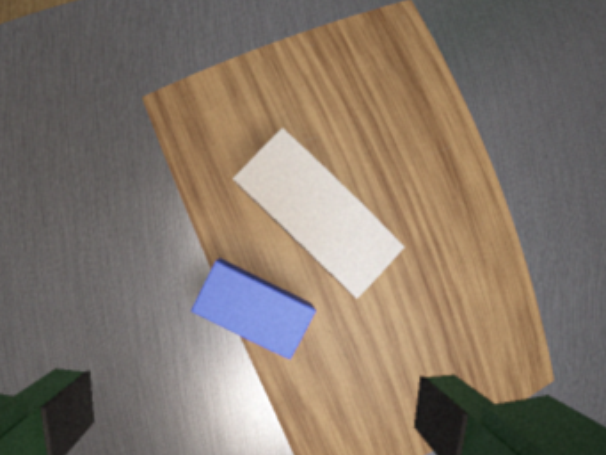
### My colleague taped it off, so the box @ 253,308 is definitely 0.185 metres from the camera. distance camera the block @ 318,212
0.189 metres

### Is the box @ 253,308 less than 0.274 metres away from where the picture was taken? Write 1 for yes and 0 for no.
1

